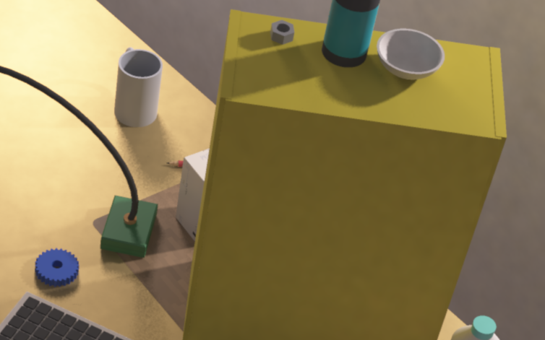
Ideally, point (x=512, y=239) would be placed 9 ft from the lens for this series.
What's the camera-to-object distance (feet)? 8.4 ft.
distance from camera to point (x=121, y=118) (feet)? 7.7 ft.
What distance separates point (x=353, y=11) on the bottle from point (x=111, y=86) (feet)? 2.4 ft.
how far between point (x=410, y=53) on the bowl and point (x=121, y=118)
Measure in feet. 2.1 ft.
